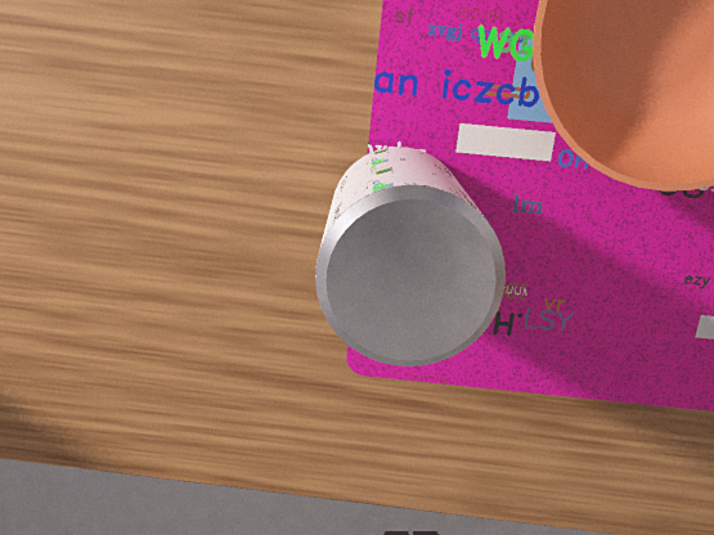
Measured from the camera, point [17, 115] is 13.7 inches away.
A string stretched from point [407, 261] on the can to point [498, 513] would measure 9.1 inches.
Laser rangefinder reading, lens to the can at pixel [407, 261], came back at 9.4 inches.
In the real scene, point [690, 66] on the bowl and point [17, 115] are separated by 12.8 inches, point to point.
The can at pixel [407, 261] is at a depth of 9.4 inches.
